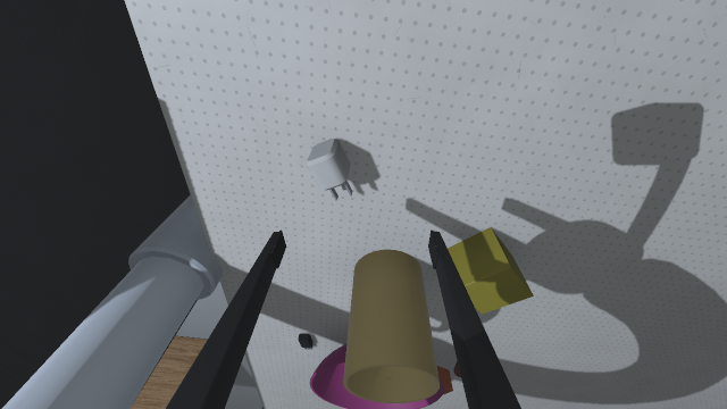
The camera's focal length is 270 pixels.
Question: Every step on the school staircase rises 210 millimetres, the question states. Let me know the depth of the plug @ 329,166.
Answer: 185 millimetres

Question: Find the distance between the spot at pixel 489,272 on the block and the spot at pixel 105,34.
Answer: 693 millimetres

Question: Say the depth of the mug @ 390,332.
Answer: 208 millimetres

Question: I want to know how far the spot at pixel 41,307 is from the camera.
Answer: 413 millimetres

